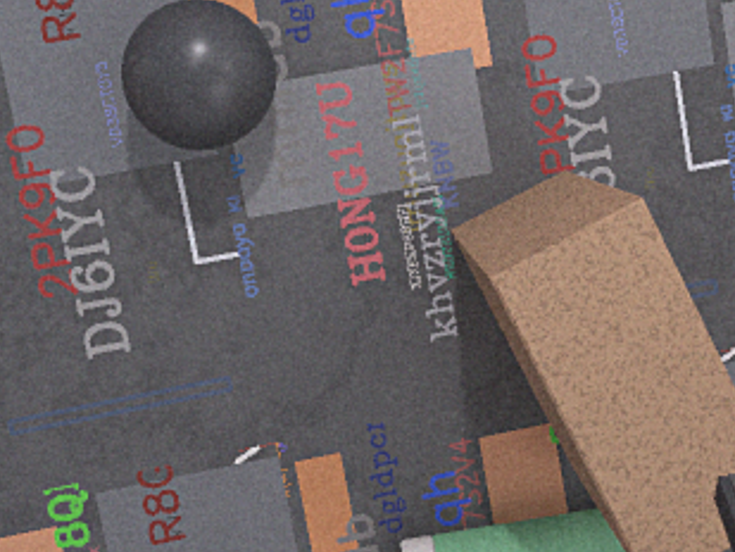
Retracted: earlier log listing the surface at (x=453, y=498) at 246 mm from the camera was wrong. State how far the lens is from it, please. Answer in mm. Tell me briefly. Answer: Seen from the camera, the surface at (x=453, y=498) lies at a depth of 319 mm.
